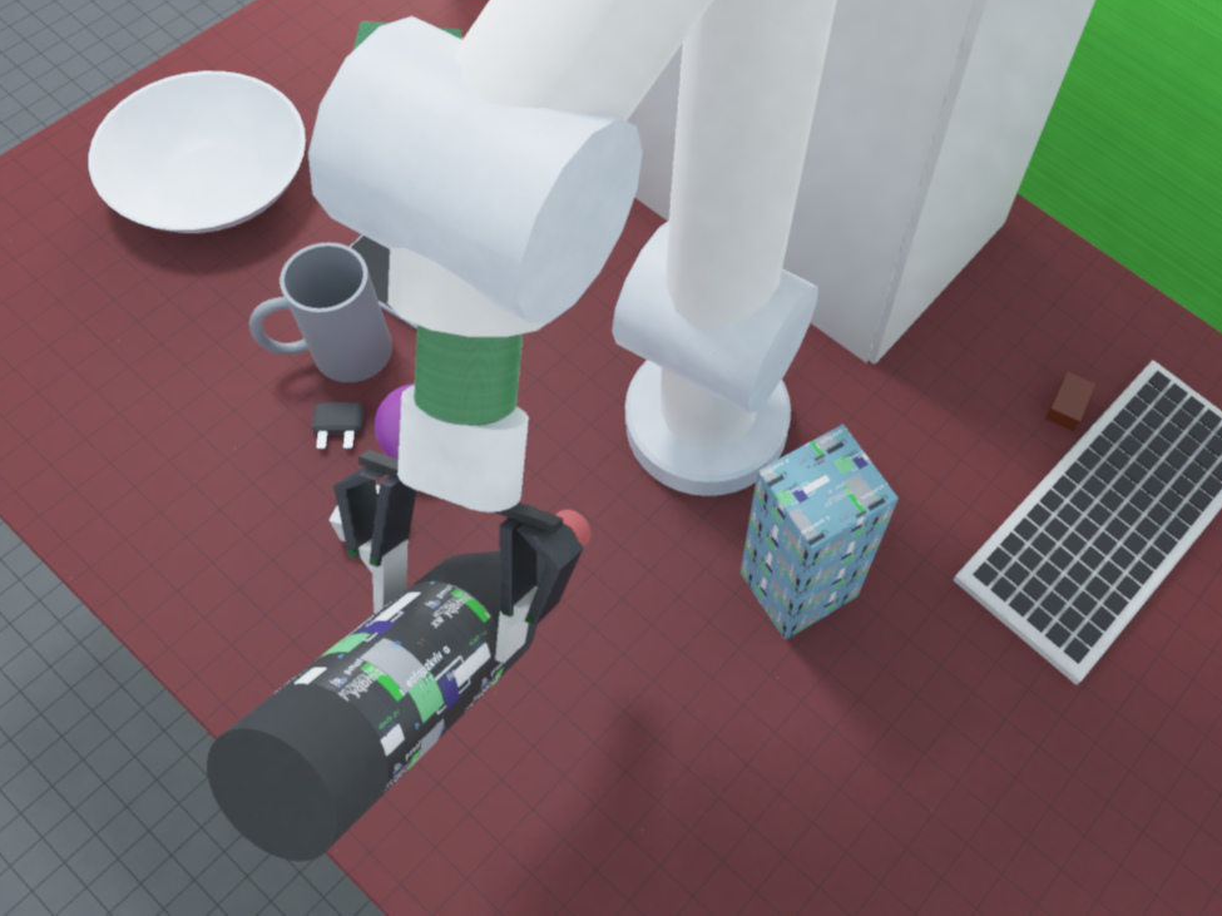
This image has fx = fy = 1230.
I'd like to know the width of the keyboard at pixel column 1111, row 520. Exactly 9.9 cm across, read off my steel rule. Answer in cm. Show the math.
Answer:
True size ≈ 9.9 cm, as given
So the width is 9.9 cm.
